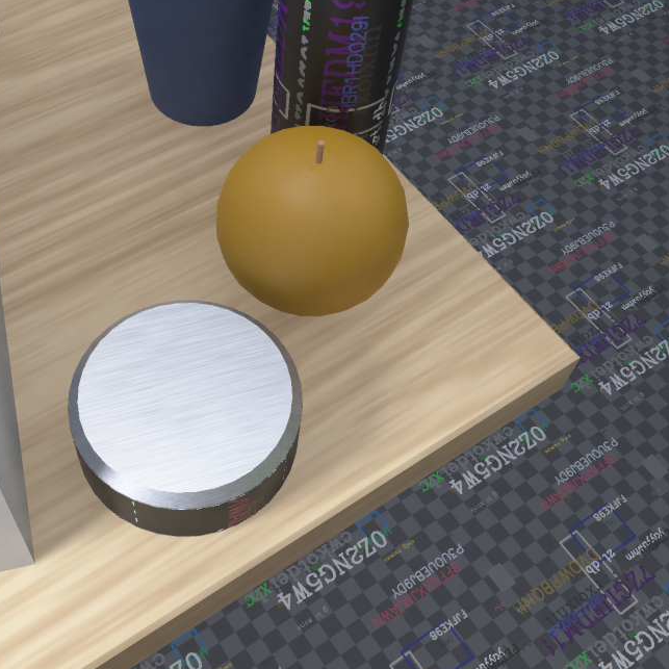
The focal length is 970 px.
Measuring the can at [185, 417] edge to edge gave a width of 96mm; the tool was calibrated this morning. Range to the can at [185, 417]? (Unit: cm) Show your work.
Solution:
Actual size ≈ 9.6 cm, as given
Opposite edges: (69, 418), (301, 418)
Apparent size = 301 - 69 = 232 px
Depth = focal length × actual size / apparent size = 970 × 9.6 / 232 = 40.1 cm
